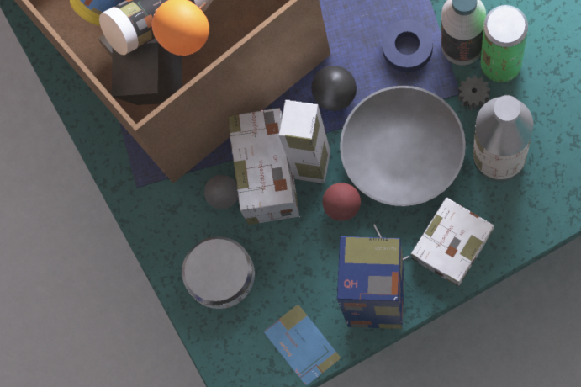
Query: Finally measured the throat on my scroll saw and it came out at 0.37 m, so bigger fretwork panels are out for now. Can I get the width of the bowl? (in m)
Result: 0.15
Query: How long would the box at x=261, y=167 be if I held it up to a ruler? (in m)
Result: 0.13
